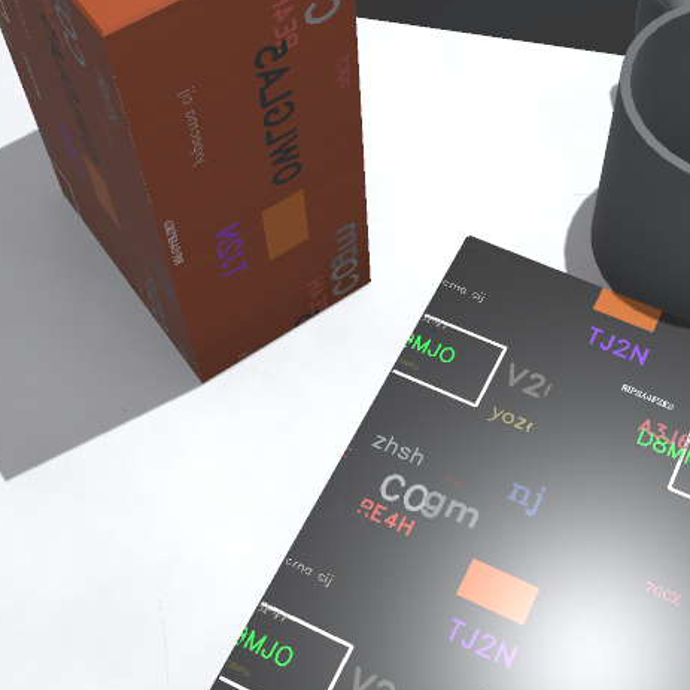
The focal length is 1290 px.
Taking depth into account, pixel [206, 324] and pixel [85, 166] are 0.06 metres apart.
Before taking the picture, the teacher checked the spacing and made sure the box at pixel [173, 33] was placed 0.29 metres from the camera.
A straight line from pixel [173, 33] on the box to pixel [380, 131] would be 0.18 metres long.
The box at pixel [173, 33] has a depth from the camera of 0.29 metres.
